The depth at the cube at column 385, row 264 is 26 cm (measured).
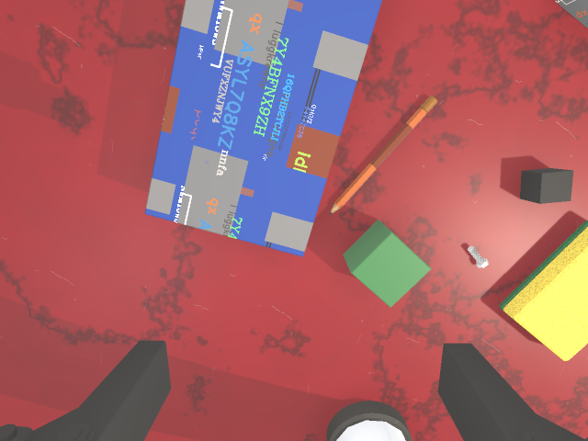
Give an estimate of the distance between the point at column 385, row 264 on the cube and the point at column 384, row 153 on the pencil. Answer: I get 9.1 cm.
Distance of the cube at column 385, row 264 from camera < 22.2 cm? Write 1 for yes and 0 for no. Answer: 0
